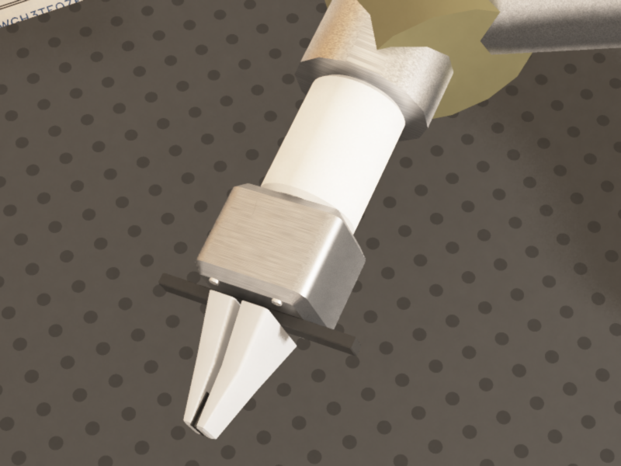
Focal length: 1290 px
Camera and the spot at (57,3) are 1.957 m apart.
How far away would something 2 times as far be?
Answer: 3.914 m
